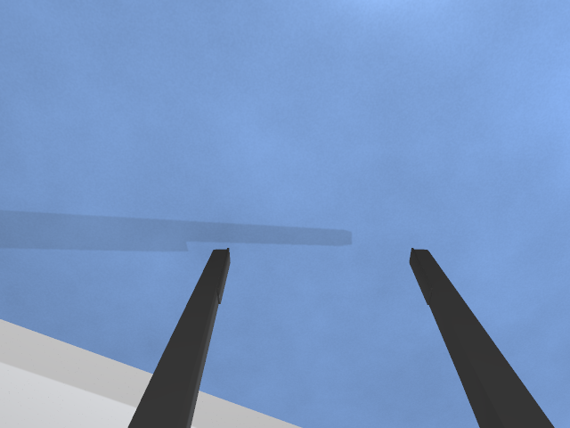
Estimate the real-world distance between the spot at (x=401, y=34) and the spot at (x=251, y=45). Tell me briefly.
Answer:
About 48 mm apart.
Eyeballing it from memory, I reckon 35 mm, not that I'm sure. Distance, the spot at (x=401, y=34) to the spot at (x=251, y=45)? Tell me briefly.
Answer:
About 48 mm.
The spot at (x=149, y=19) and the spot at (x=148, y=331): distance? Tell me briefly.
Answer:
Somewhere around 127 mm.
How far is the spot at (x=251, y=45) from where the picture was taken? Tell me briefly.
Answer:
It's 128 mm away.
